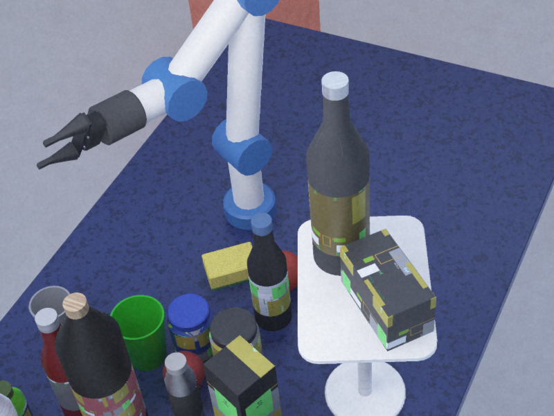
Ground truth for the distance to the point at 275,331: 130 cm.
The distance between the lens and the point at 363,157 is 96.6 cm.
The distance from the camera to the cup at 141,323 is 127.9 cm.
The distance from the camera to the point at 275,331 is 130 cm.
